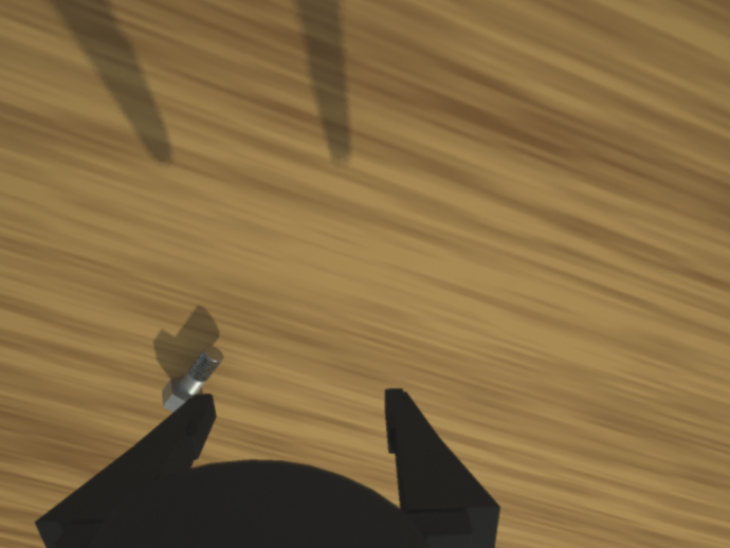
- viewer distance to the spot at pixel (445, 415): 219 mm.
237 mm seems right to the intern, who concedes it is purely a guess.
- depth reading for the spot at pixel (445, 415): 219 mm.
